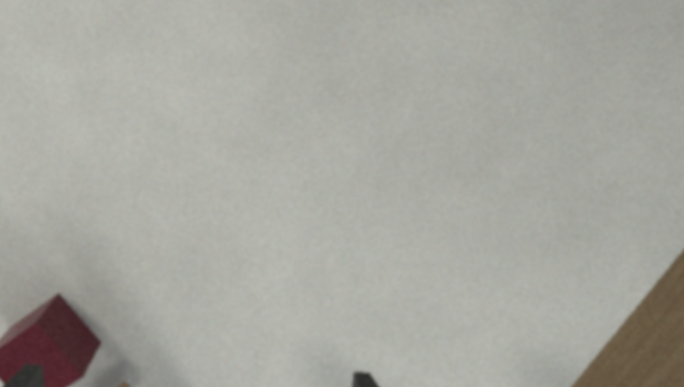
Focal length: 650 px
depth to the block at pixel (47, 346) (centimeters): 23.1
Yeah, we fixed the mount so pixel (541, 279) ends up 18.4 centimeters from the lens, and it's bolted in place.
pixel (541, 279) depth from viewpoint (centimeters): 18.4
